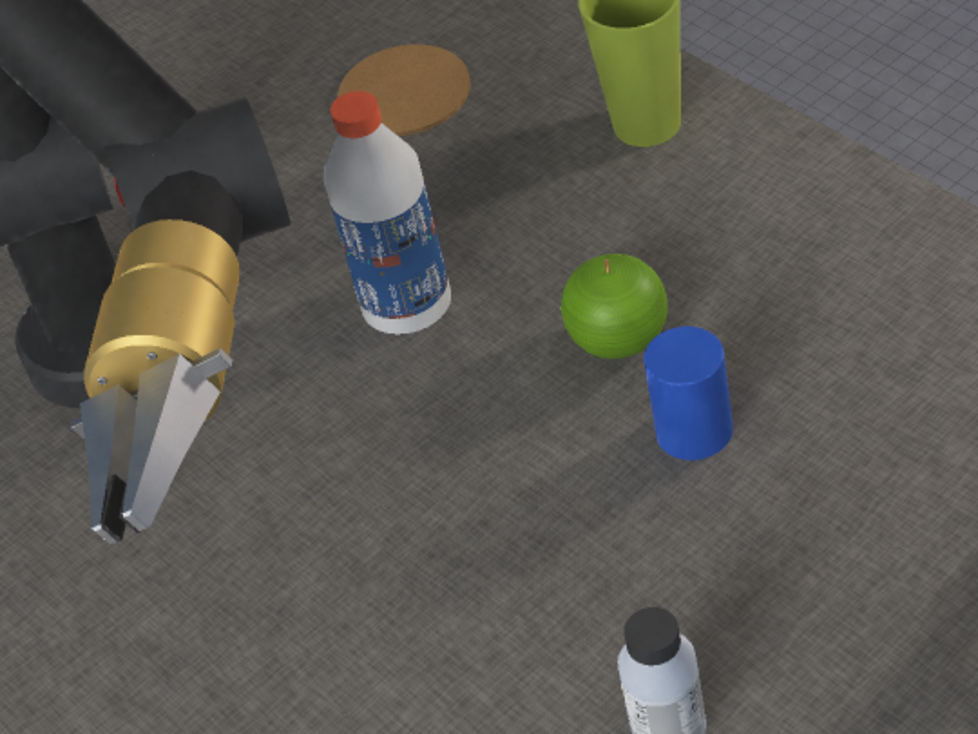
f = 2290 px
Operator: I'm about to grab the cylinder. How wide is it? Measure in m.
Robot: 0.05 meters
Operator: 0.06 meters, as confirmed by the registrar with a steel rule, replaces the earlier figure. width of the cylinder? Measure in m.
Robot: 0.06 meters
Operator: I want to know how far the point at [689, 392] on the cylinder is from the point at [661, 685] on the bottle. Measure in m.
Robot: 0.27 meters
